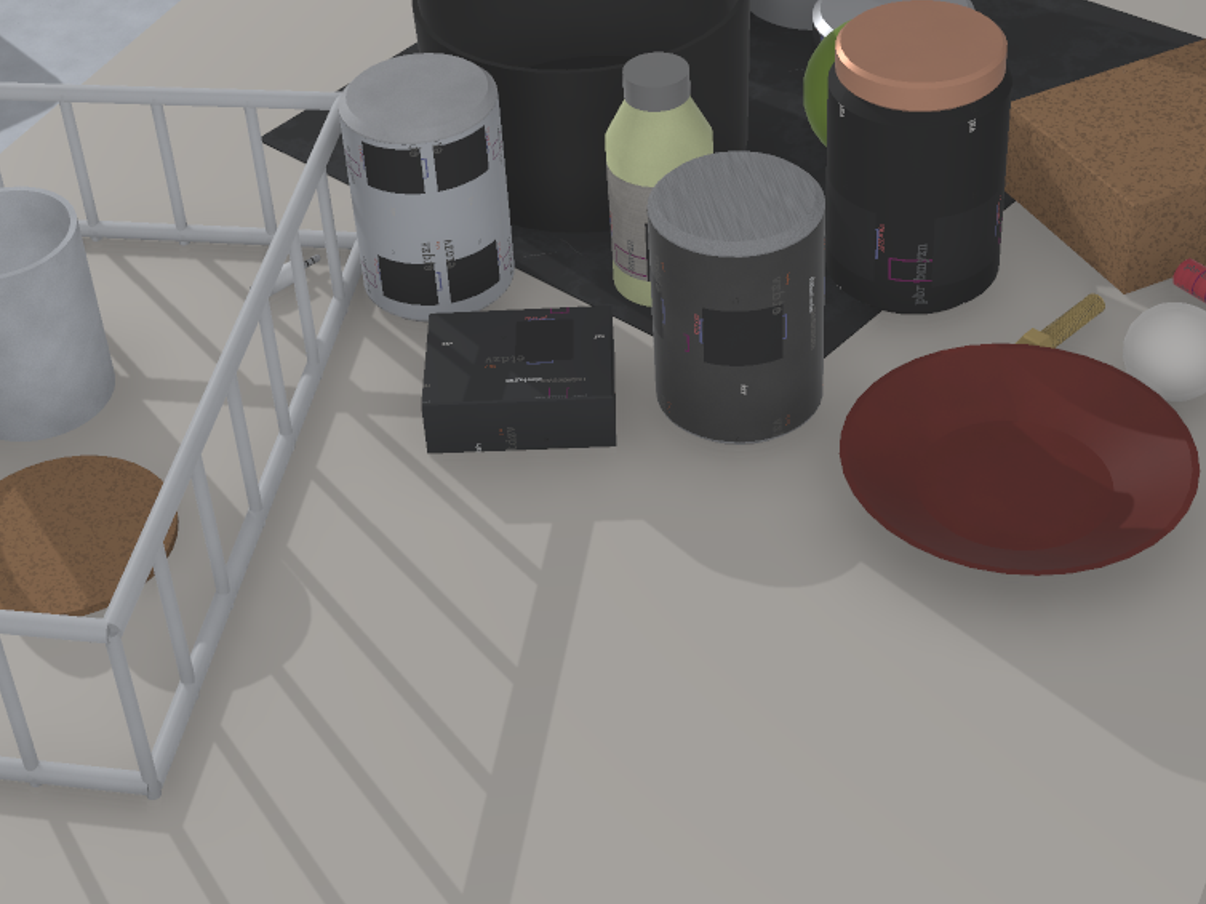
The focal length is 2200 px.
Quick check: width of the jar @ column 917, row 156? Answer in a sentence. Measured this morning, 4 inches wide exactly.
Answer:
The true width of the jar @ column 917, row 156 is 4 inches.
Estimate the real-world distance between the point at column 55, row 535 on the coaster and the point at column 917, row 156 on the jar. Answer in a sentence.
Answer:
A string stretched from the point at column 55, row 535 on the coaster to the point at column 917, row 156 on the jar would measure 21 inches.
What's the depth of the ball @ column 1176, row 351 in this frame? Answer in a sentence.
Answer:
In camera coordinates, the ball @ column 1176, row 351 has a depth of 47.6 inches.
